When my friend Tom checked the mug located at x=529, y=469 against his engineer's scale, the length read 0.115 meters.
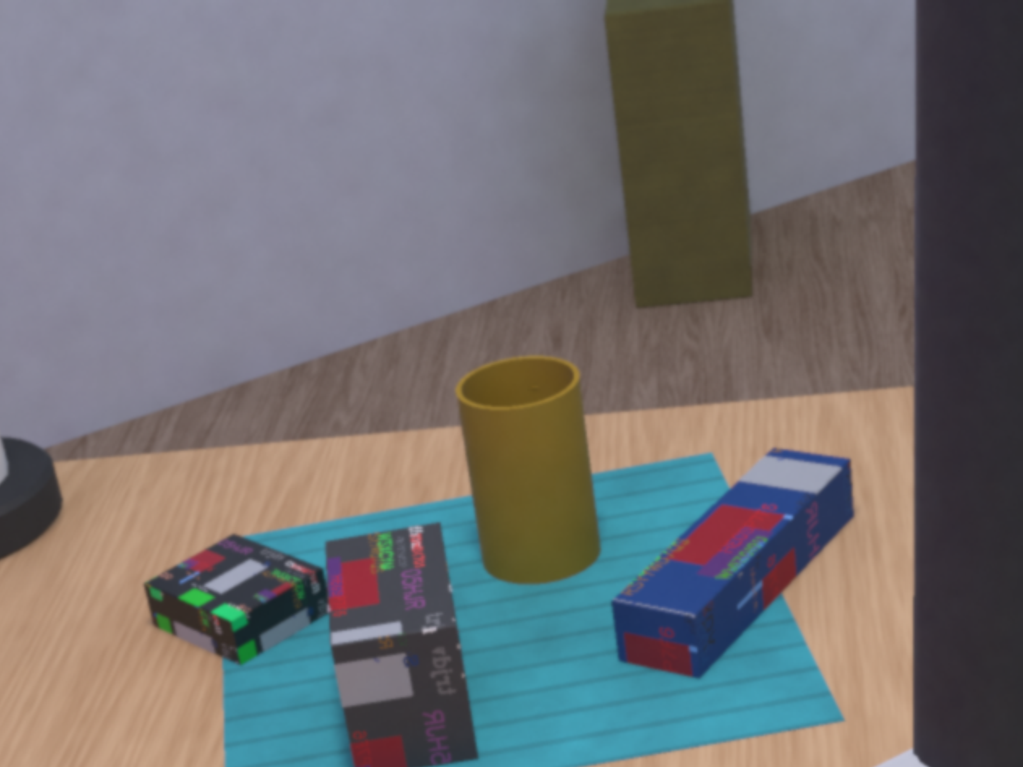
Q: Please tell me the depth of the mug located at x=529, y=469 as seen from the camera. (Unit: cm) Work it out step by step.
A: Real size ~ 11.5 cm, as given
Edges: (514, 359), (542, 583)
Size in pixels = sqrt((542 - 514)**2 + (583 - 359)**2) = 226 px
Focal length ~ 2160 px
Distance from the camera = focal length * real size / size in pixels = 2160 * 11.5 / 226 = 109.9 cm
